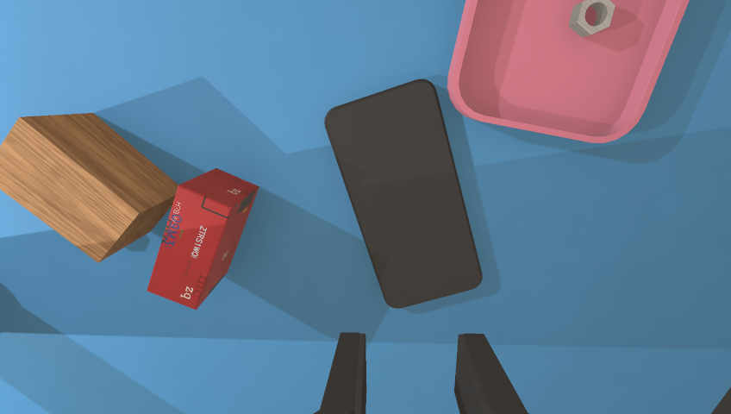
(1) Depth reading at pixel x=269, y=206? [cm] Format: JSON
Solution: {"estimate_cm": 26.2}
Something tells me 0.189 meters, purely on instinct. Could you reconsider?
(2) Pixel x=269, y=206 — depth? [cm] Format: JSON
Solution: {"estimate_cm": 26.2}
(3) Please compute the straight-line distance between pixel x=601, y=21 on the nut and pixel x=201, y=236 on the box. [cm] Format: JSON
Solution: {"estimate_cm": 27.1}
